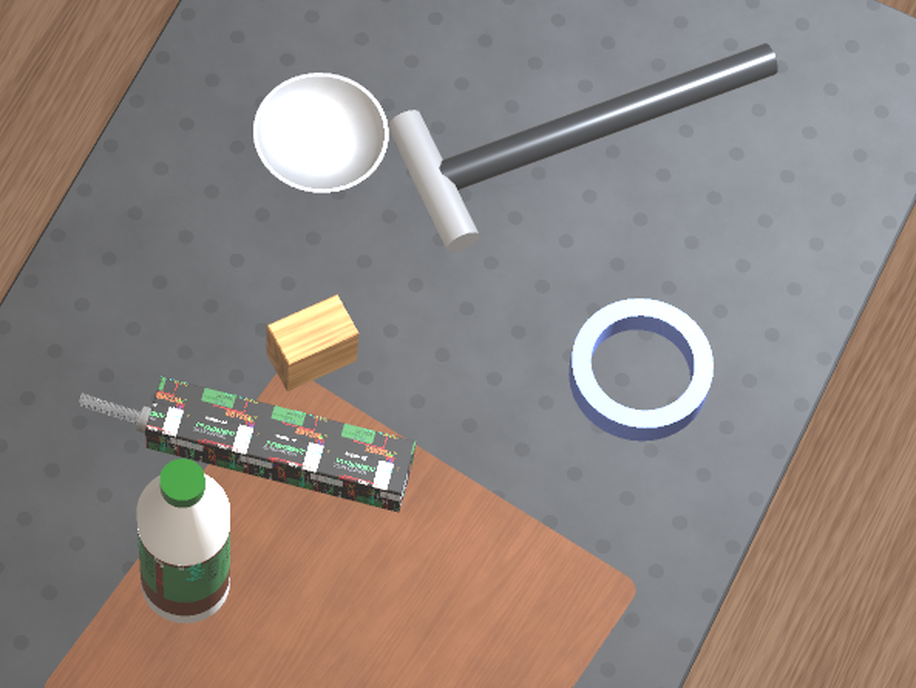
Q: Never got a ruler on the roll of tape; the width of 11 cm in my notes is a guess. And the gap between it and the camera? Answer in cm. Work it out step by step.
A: True span ≈ 10.2 cm
Opposite edges: (572, 352), (708, 387)
Span in pixels = √((708 - 572)² + (387 - 352)²) = 140 px
Focal length ≈ 3360 px
Depth = focal length · true span / span in pixels = 3360 · 10.2 / 140 = 244.8 cm
